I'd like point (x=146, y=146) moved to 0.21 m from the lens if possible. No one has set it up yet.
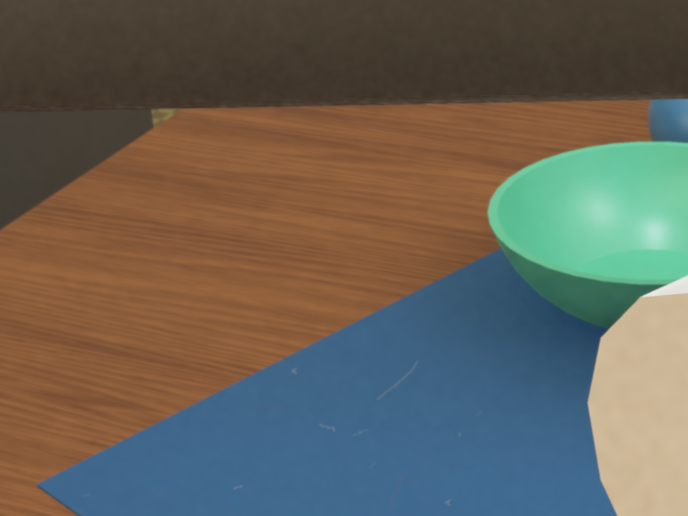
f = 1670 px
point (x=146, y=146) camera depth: 0.71 m
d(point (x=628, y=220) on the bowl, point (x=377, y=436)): 0.144 m
